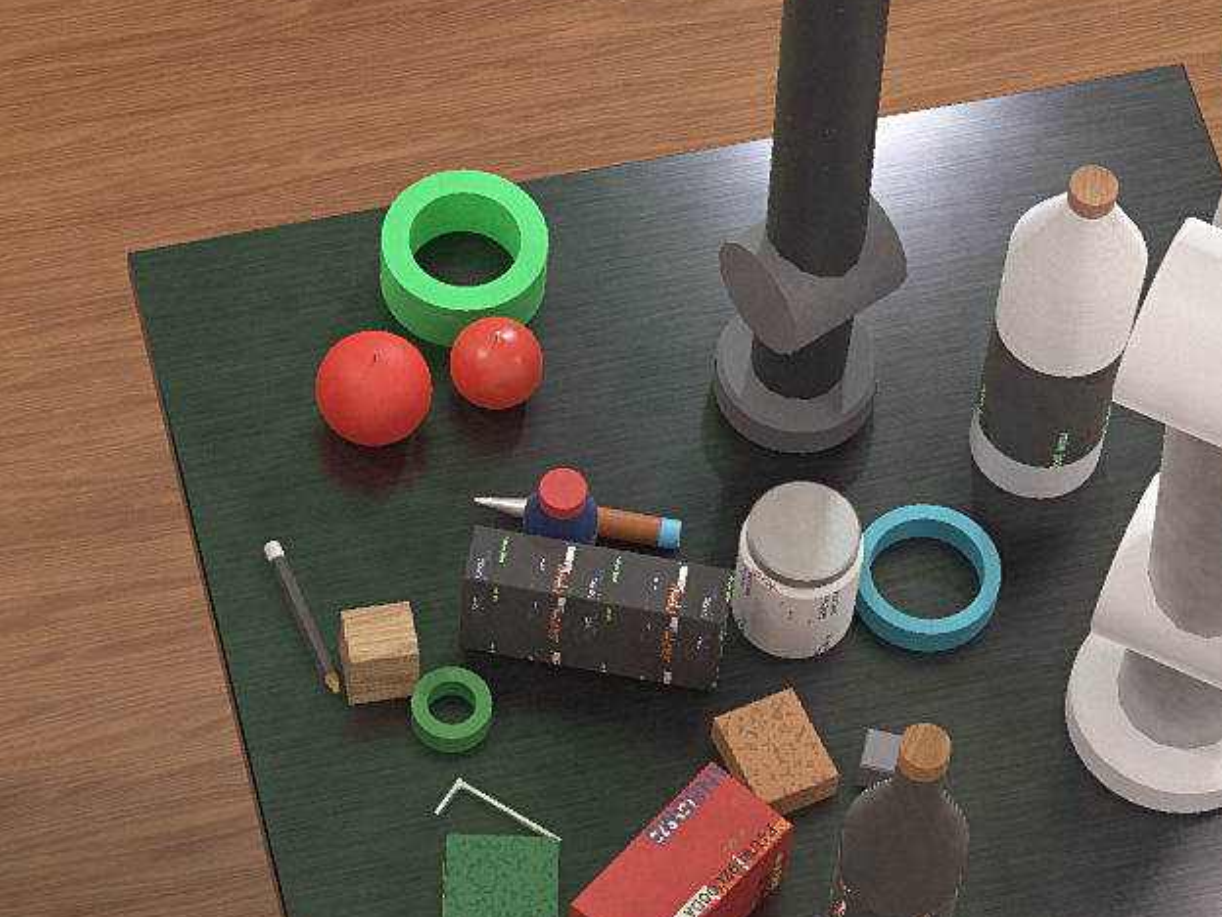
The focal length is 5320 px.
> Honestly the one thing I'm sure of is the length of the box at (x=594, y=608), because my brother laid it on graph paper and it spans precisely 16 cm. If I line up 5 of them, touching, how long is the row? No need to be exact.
80 cm
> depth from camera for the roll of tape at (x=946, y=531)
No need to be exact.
334 cm
